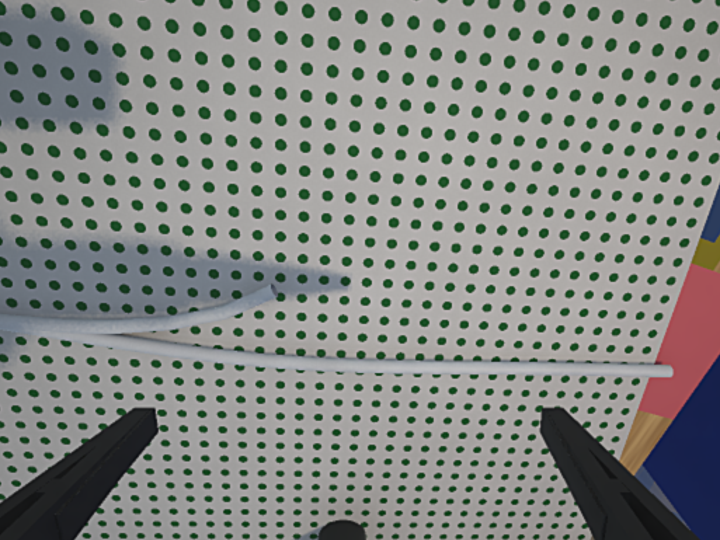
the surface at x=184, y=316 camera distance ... 20 cm
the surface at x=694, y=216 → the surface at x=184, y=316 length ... 23 cm
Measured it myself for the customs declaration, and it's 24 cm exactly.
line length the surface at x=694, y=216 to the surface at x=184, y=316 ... 24 cm
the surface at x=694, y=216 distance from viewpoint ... 20 cm
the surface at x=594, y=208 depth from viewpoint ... 20 cm
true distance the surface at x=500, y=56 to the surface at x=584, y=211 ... 8 cm
